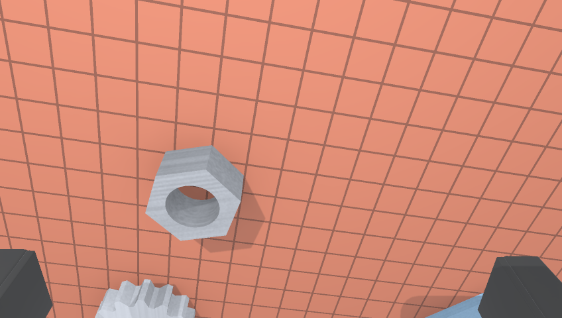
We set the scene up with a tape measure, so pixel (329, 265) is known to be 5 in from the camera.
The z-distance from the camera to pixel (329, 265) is 5 in.
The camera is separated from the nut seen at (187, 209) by 4.3 in.
